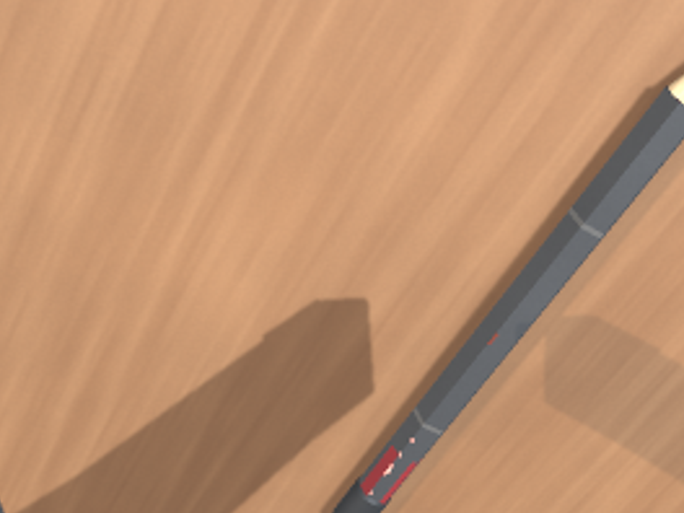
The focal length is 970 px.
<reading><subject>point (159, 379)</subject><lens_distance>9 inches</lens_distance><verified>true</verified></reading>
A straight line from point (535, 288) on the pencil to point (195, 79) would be 3 inches long.
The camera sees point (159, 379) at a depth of 9 inches.
